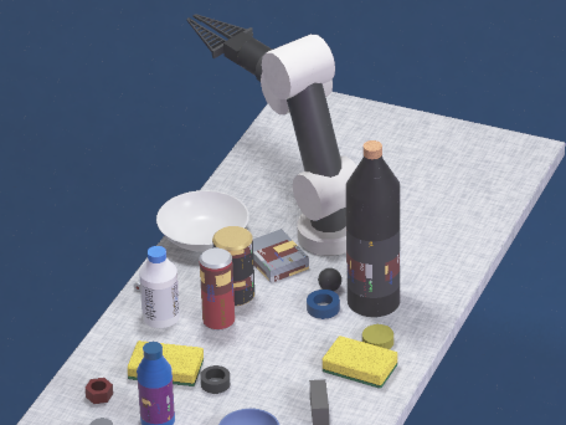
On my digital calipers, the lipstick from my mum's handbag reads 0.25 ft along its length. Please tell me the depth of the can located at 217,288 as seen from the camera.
13.5 ft.

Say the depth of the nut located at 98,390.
13.3 ft.

